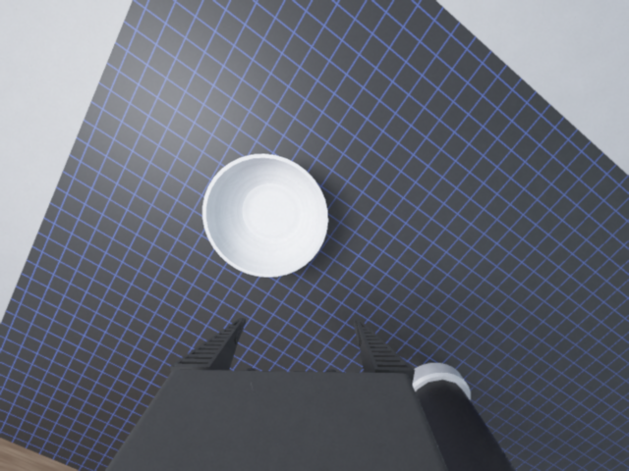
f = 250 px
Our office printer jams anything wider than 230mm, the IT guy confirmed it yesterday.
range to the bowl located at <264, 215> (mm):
289
